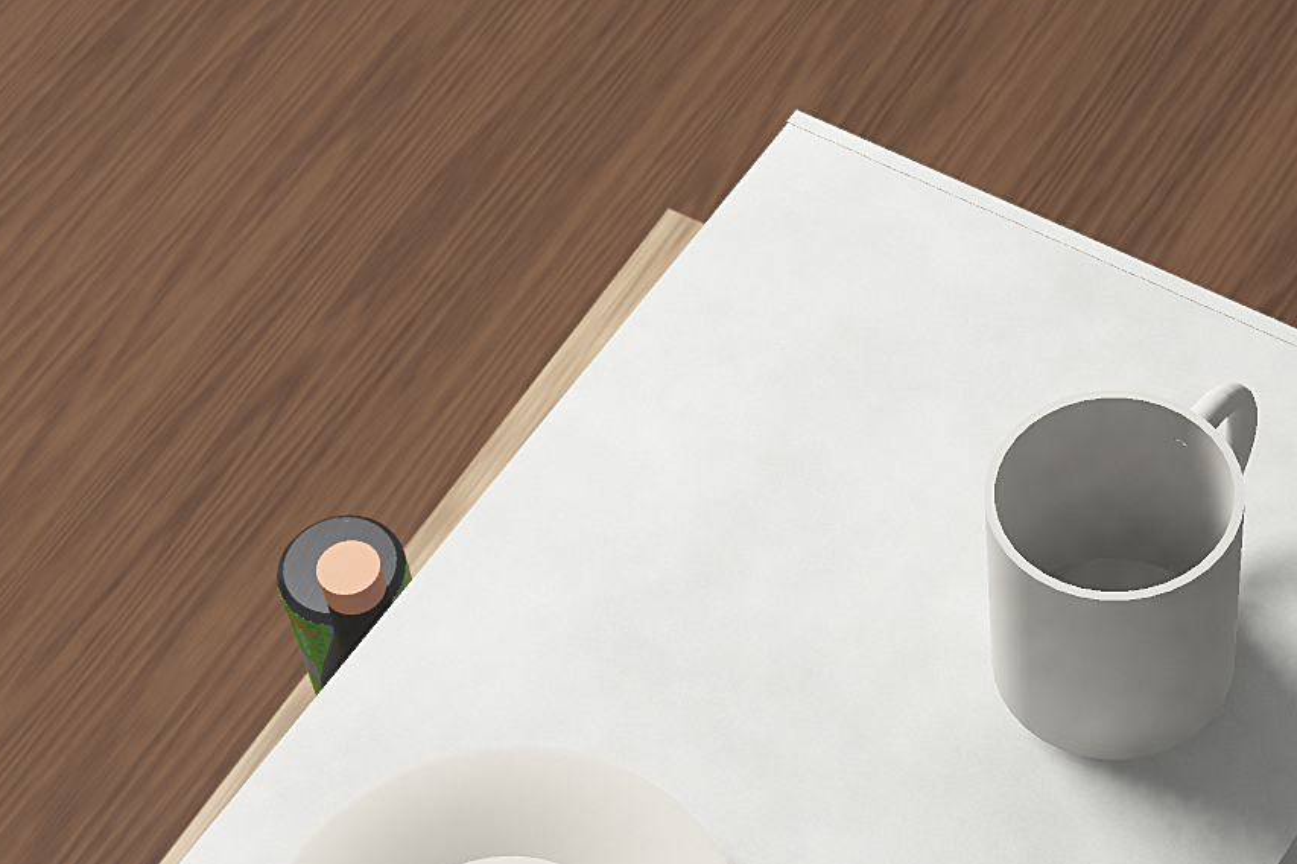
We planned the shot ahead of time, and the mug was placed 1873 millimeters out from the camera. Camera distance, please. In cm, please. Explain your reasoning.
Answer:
Distance from the camera ~ 187.3 cm, as given
There's nothing to calculate: the depth is 187.3 cm.
